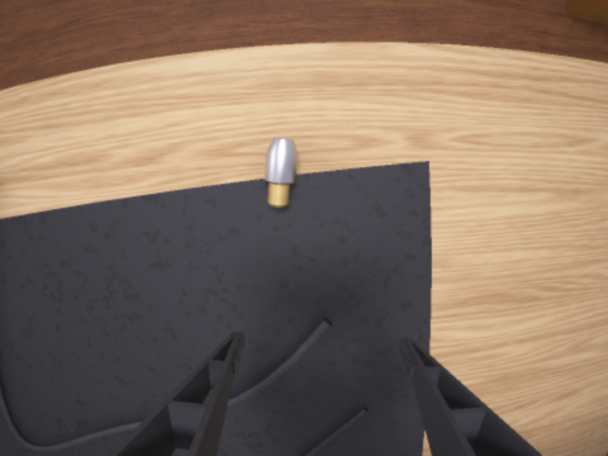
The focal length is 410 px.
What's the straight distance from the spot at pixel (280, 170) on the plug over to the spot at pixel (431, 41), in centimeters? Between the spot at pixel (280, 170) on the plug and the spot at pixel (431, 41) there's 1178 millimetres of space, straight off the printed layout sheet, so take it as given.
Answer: 117.8 cm.
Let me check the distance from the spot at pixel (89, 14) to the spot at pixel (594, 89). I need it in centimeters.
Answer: About 139.4 cm.
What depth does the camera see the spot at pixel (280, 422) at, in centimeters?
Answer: About 30.2 cm.
